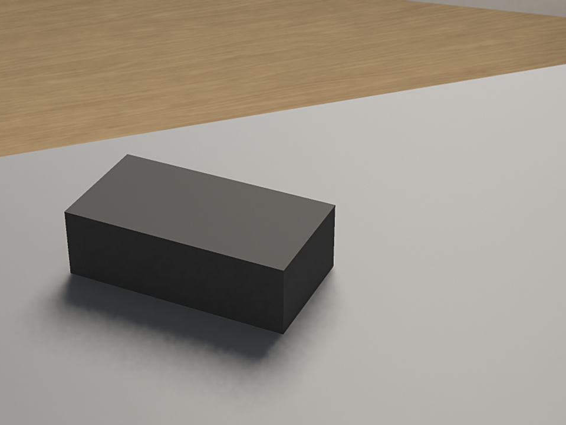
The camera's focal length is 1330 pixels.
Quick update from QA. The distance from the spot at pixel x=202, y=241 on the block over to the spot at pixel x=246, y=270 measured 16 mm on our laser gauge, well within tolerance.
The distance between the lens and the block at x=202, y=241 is 375 mm.
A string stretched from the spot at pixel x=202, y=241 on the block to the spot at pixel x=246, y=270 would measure 16 mm.
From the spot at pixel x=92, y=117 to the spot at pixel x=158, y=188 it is 2018 mm.
